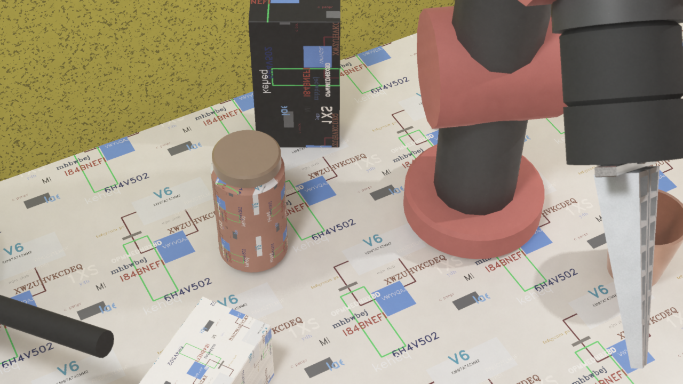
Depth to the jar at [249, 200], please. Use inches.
39.6
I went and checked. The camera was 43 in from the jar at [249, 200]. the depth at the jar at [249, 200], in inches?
43
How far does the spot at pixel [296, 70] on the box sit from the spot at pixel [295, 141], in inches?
4.2
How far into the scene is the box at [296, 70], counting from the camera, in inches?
47.9
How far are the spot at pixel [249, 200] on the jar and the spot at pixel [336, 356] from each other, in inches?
6.8
